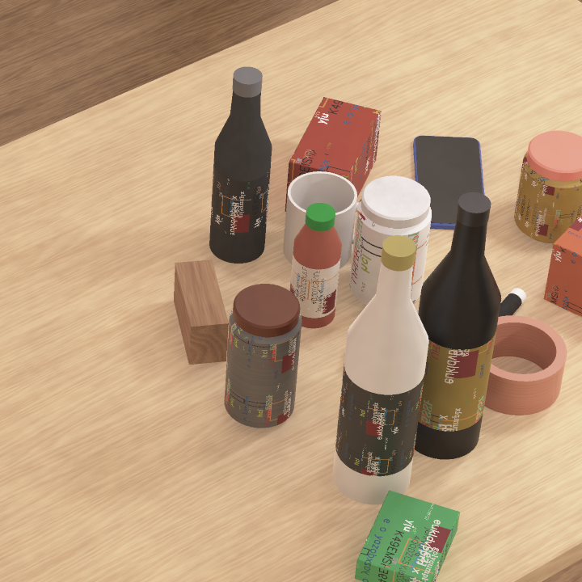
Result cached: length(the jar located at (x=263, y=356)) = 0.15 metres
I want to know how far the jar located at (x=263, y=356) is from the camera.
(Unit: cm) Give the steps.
True size = 15.0 cm (given)
Endpoints: (256, 427), (268, 284)
Apparent size = √((268 − 256)² + (427 − 284)²) = 144 px
Focal length ≈ 2510 px
Distance from the camera = focal length × true size / apparent size = 2510 × 15.0 / 144 = 261.5 cm
